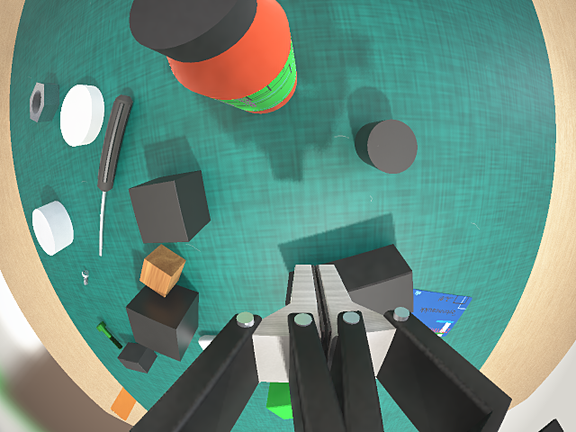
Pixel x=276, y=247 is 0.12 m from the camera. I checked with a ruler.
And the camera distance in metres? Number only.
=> 0.12
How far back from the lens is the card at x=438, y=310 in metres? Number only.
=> 0.128
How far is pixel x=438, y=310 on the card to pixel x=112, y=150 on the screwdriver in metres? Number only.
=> 0.225
